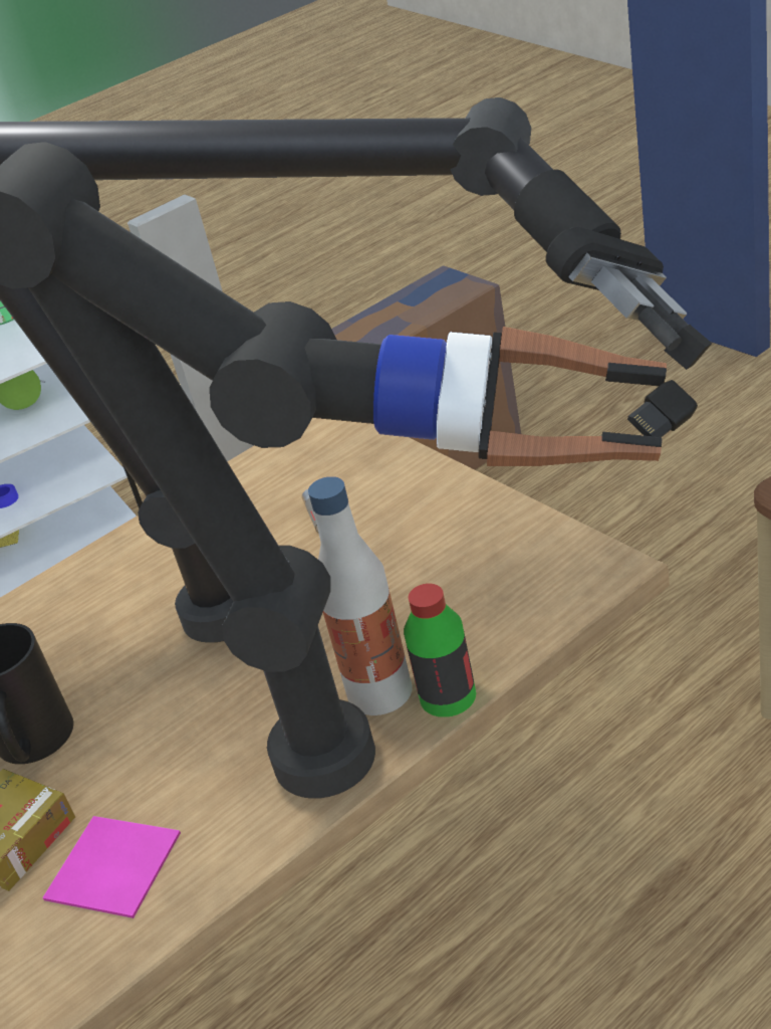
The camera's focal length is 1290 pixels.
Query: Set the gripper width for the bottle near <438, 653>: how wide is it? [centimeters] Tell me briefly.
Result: I'd estimate 5.1 centimeters.
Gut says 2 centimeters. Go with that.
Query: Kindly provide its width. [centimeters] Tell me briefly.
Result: Somewhere near 5.1 centimeters.
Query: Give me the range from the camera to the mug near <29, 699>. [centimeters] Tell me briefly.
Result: 115 centimeters from the camera.
